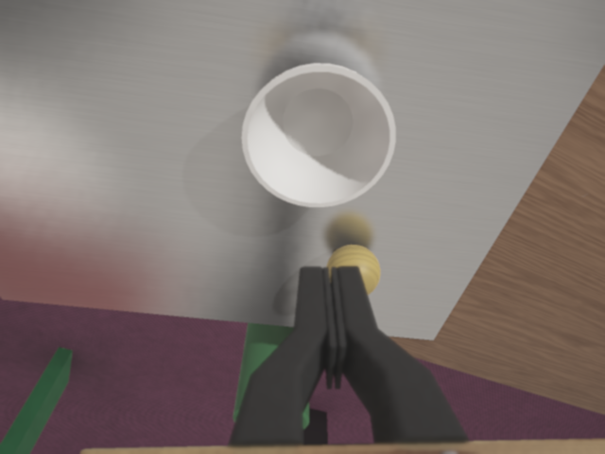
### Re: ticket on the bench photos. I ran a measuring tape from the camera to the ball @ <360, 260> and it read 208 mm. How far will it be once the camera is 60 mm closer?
148 mm

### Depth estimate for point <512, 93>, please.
170 mm

